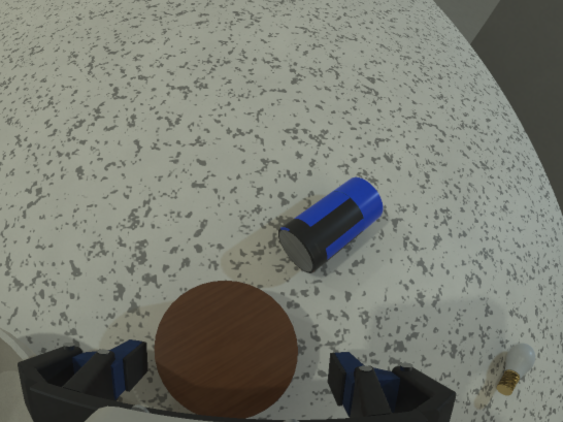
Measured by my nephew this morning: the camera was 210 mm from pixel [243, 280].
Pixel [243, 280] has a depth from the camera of 210 mm.
